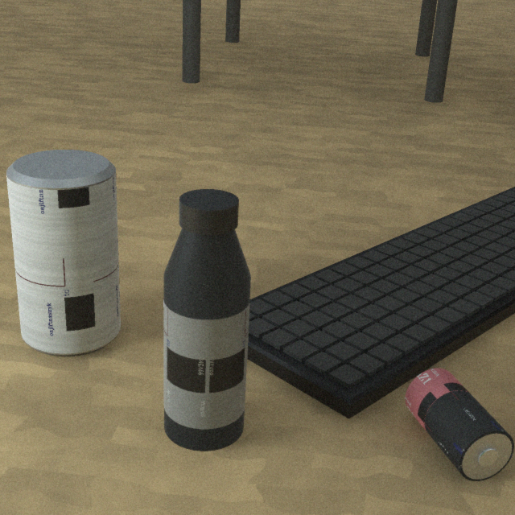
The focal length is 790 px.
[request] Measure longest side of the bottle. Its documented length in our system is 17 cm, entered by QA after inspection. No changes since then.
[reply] It's 17 cm long.
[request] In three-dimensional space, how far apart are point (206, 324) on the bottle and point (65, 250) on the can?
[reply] Straight line: 14.7 cm.
